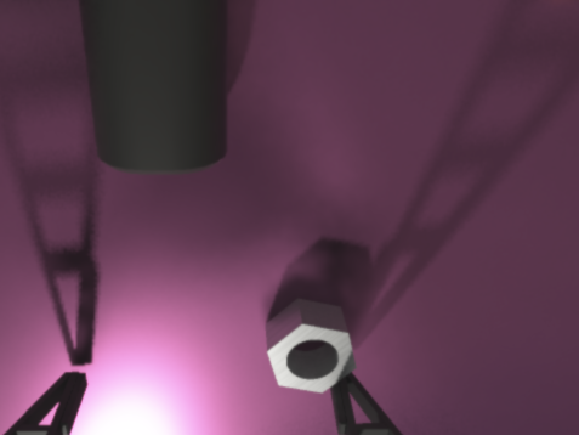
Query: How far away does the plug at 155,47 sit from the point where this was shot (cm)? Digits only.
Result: 8.5
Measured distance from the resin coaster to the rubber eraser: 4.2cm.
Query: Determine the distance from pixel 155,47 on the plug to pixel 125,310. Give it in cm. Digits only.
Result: 7.1
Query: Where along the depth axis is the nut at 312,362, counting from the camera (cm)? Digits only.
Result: 13.9
